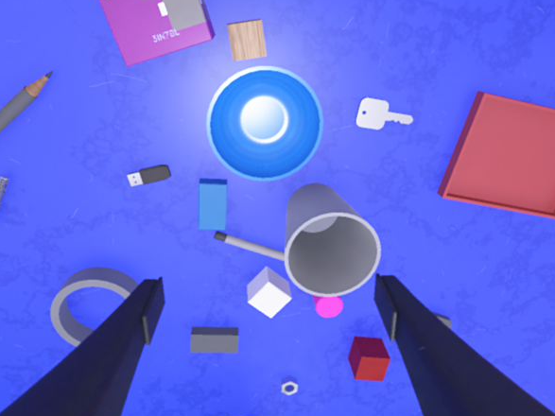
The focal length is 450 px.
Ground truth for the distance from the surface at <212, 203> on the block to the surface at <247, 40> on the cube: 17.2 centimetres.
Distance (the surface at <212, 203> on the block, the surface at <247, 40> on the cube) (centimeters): 17.2
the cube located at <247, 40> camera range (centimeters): 39.8
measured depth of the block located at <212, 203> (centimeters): 47.7
